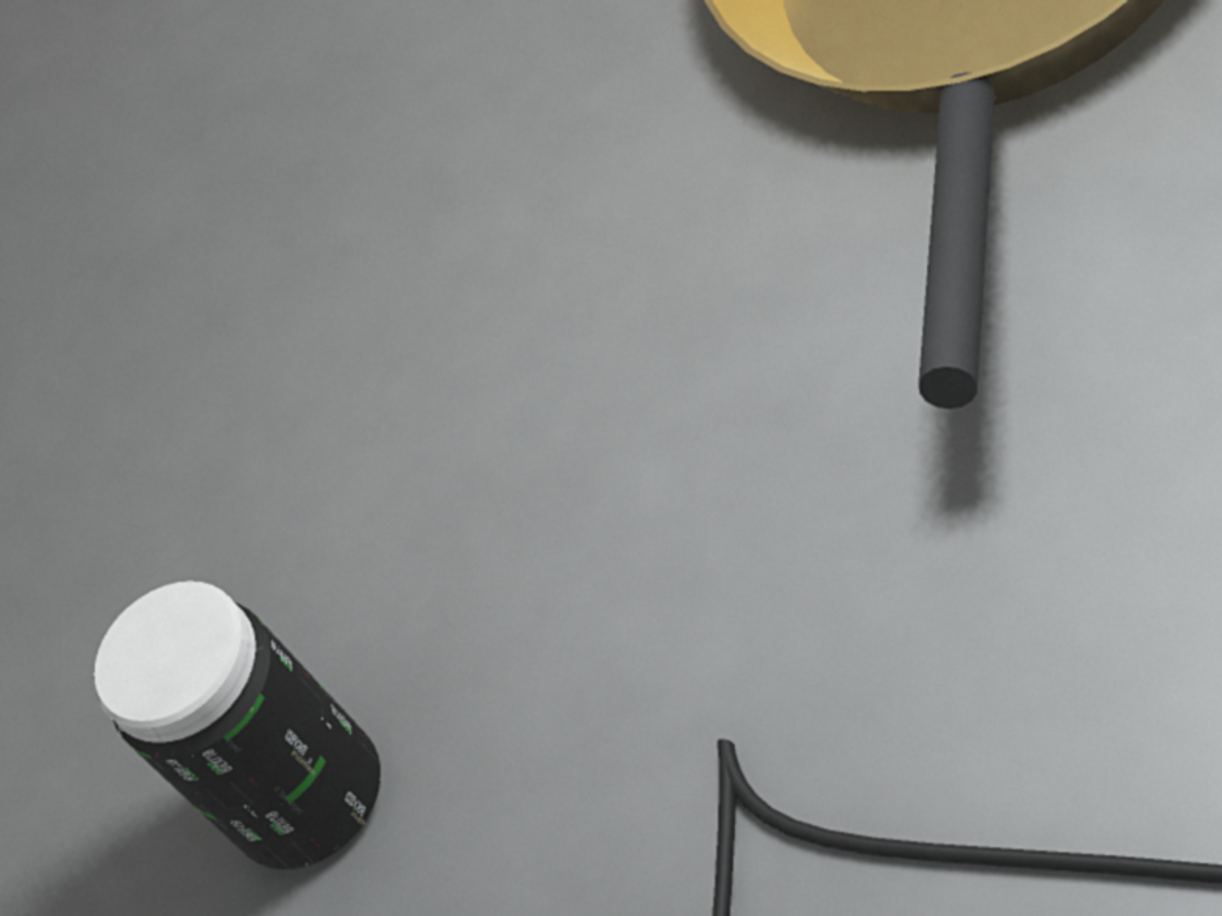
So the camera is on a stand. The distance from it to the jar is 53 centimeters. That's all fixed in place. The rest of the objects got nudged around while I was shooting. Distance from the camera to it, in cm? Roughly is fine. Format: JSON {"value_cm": 53}
